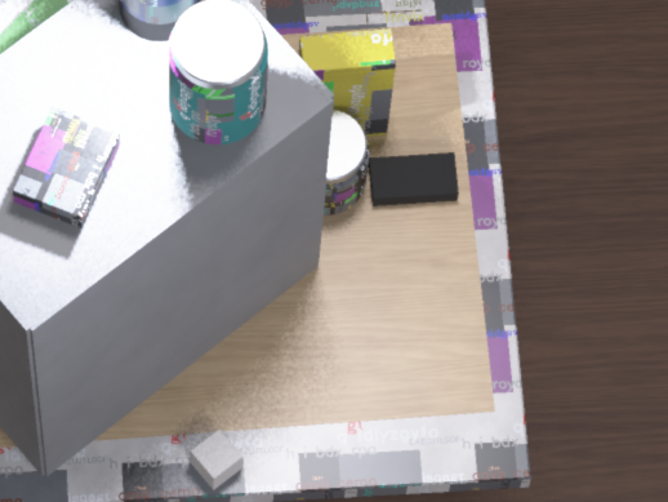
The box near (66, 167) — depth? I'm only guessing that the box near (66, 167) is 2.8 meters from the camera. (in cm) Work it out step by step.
Real size ~ 7.2 cm
Endpoints: (31, 150), (102, 183)
Apparent size = sqrt((102 - 31)**2 + (183 - 150)**2) = 78 px
Focal length ~ 3910 px
Distance = focal length * real size / apparent size = 3910 * 7.2 / 78 = 360.9 cm
